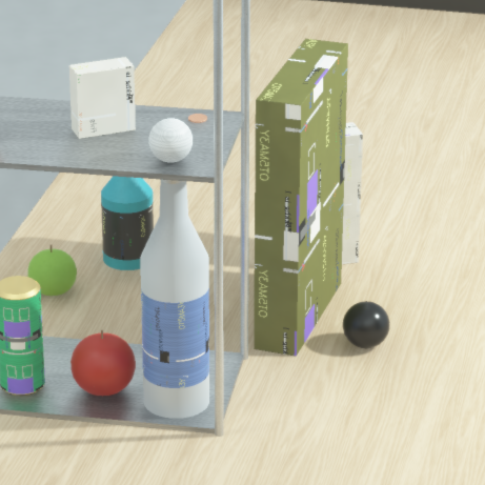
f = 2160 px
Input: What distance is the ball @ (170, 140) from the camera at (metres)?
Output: About 2.28 m.
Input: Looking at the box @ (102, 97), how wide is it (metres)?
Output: About 0.07 m.
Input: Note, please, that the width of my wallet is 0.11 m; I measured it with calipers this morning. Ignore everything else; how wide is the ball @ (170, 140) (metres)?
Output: About 0.05 m.
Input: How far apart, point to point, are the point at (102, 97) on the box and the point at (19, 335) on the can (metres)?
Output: About 0.3 m.
